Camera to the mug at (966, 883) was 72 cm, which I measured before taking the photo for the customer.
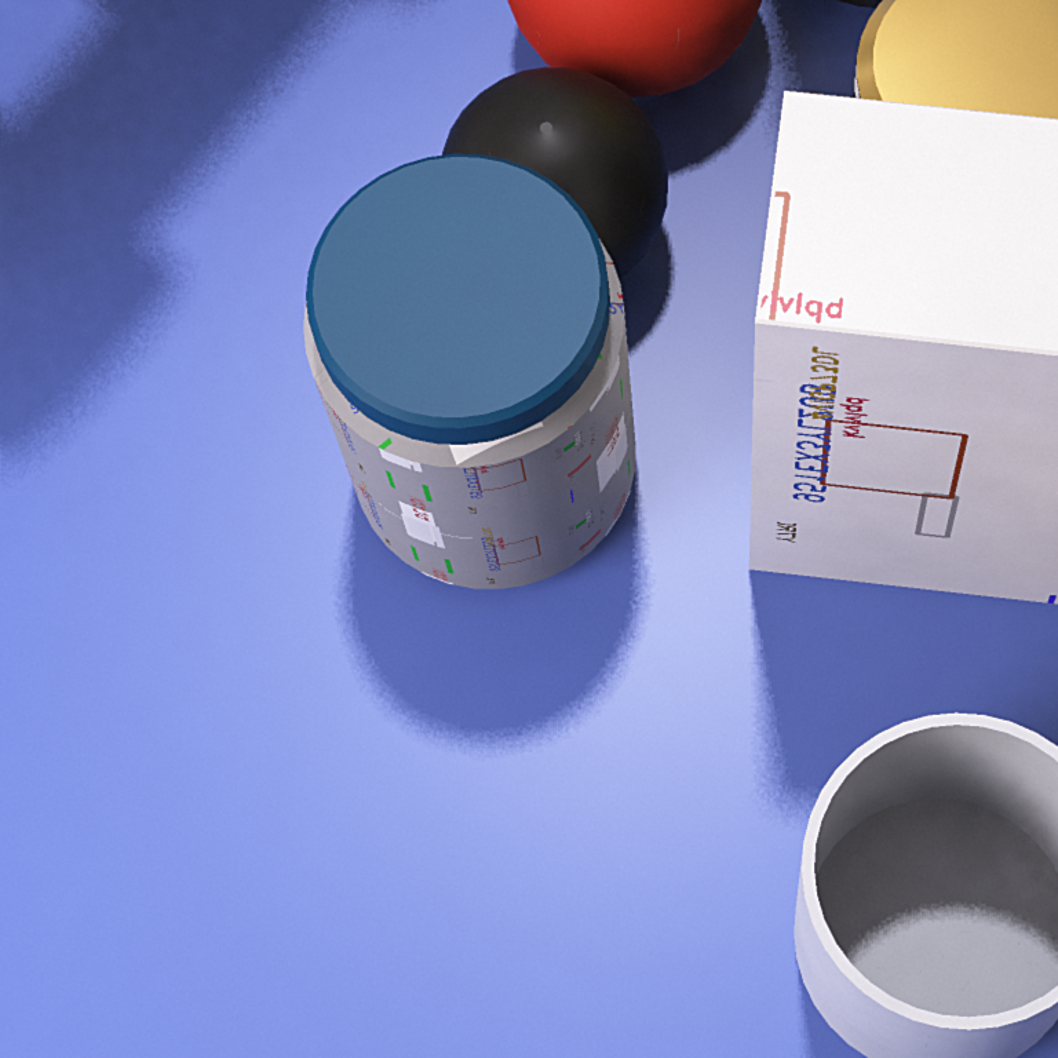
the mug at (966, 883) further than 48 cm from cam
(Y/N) Y
